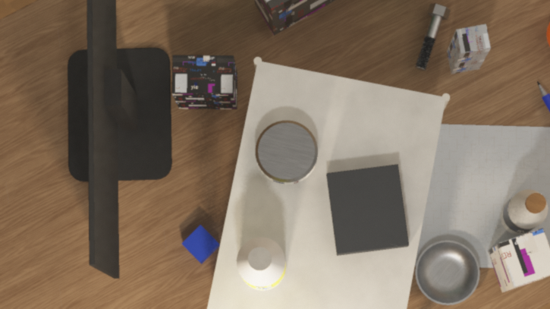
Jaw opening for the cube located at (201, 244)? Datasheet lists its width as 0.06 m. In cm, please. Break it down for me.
Real size ≈ 6.0 cm (from the question)
There's nothing to calculate: the width is 6.0 cm.
